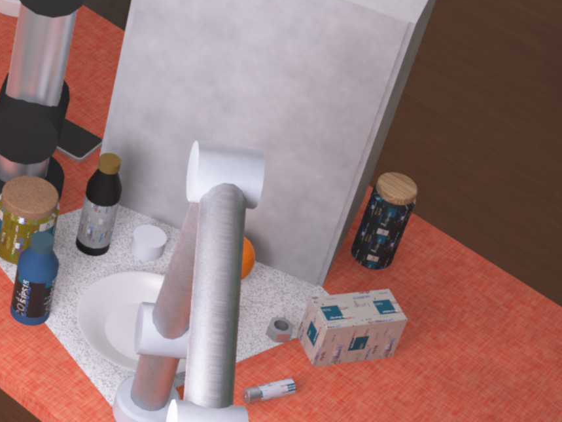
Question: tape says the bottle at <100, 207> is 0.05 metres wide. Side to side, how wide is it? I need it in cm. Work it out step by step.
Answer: Real span = 5.0 cm (given)
No estimate is needed, so the answer is 5.0 cm.
